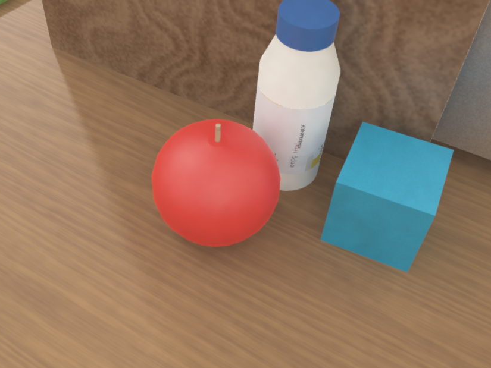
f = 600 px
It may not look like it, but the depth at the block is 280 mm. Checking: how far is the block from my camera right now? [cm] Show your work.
Depth: about 28.0 cm (given)
So the depth is 28.0 cm.
